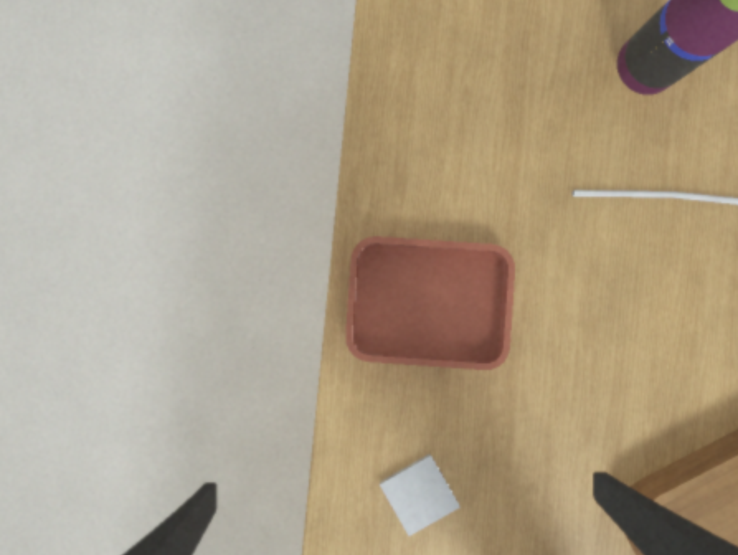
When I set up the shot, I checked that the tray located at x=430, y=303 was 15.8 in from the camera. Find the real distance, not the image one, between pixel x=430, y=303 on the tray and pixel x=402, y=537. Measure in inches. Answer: 7.5 in.
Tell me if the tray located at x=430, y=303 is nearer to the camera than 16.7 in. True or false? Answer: True.
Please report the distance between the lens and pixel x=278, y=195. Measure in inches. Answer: 43.2 in.
